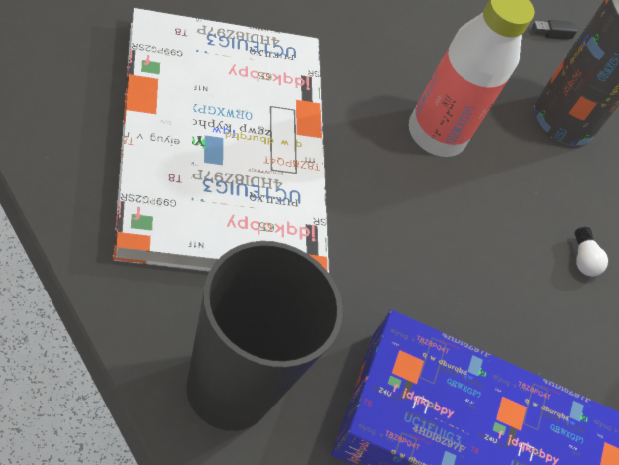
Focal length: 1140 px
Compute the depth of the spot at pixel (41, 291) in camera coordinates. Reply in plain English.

Its depth is about 141.6 centimetres.

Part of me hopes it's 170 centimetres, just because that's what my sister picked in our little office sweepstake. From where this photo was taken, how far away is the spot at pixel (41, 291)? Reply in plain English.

141.6 centimetres or so.

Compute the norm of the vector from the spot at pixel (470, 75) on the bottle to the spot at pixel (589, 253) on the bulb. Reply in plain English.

The distance is about 15.2 centimetres.

